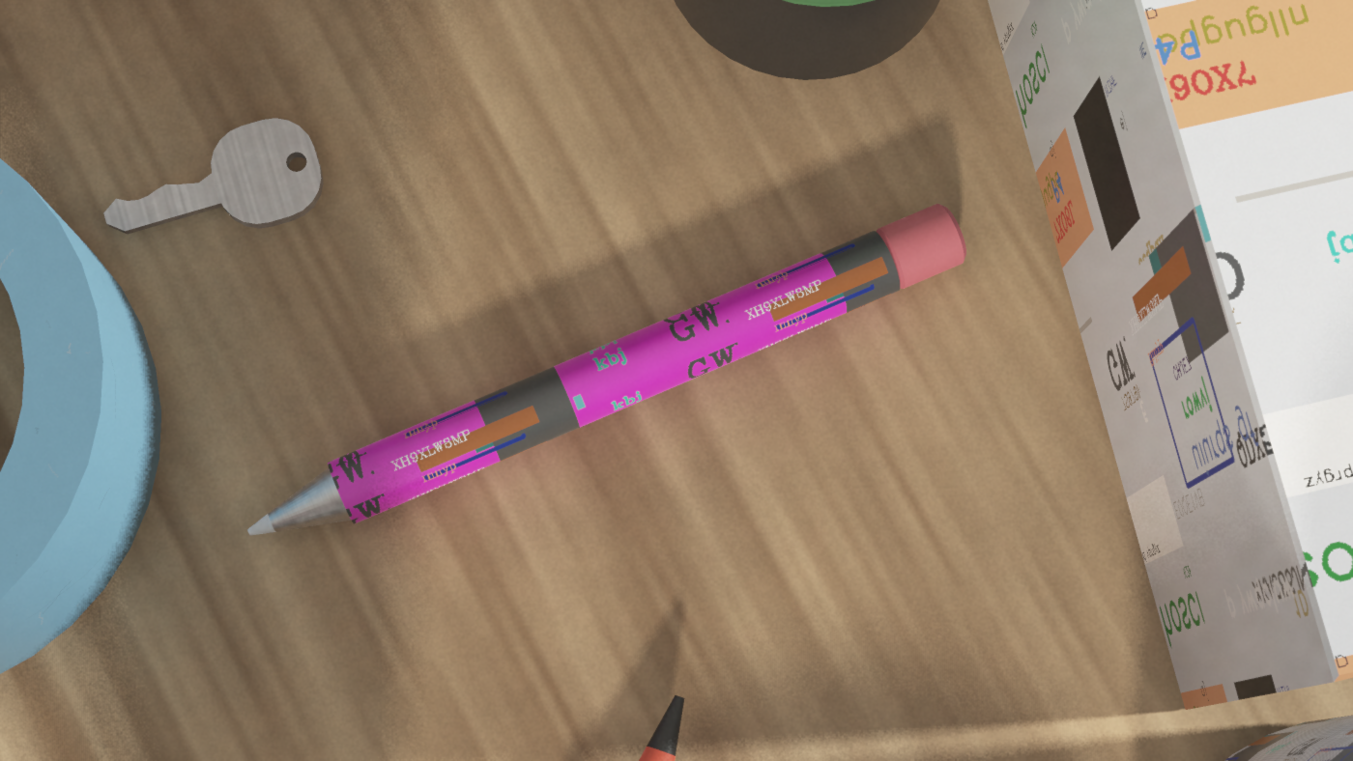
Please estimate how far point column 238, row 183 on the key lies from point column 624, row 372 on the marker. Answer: about 0.09 m
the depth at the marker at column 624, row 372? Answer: about 0.41 m
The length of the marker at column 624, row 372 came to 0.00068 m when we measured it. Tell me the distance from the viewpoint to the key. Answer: about 0.42 m
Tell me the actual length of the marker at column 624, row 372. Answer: 0.00068 m can't be right. It looks like about 0.15 m.
